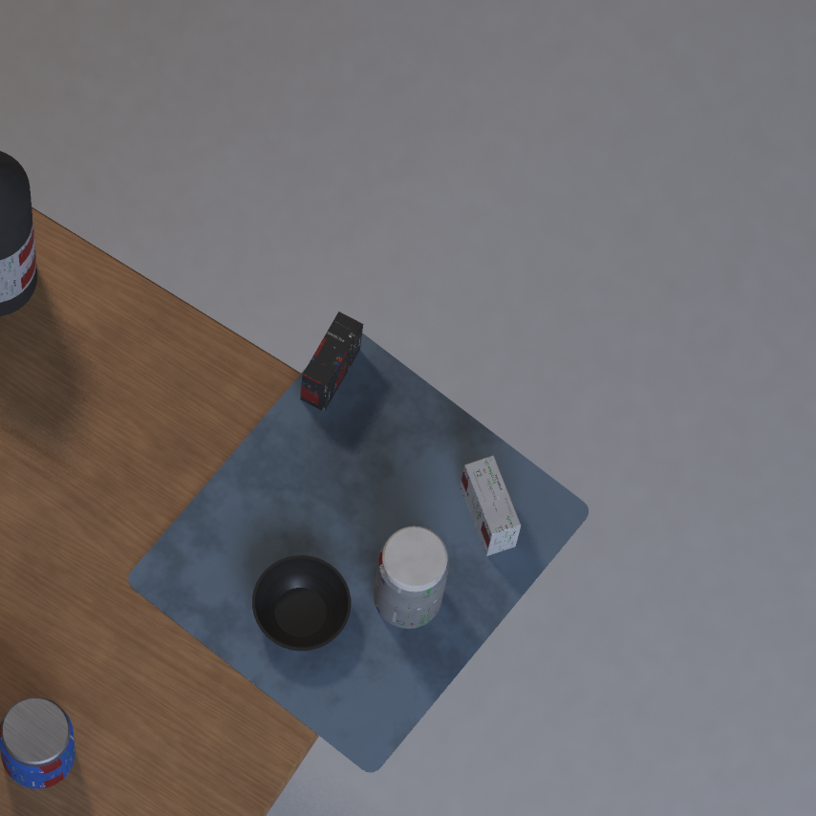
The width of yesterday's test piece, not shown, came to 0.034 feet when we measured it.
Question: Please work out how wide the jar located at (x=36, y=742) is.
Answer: Just about 0.2 feet.

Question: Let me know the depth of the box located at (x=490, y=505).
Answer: 13.4 feet, roughly.

